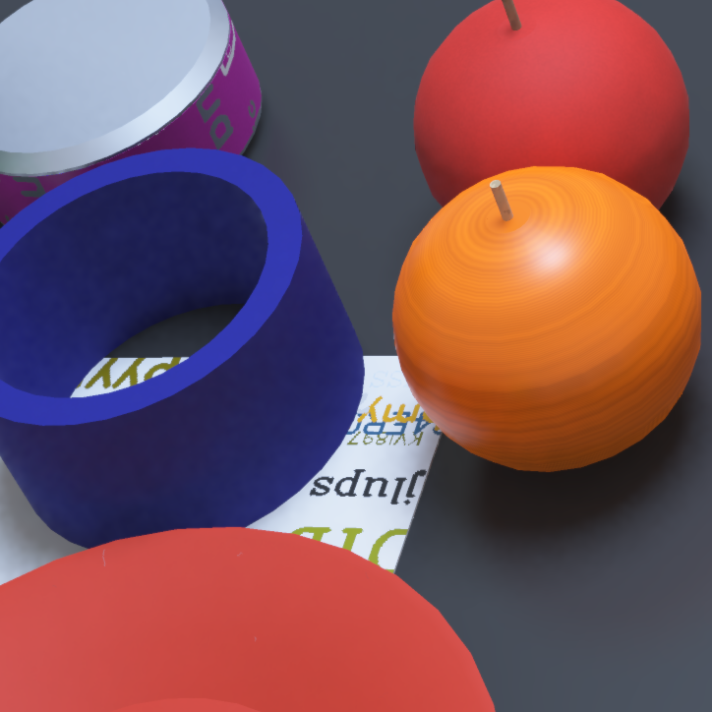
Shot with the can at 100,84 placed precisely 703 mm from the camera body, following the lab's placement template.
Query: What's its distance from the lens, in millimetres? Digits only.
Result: 703
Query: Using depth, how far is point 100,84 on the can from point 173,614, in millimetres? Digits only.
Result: 179
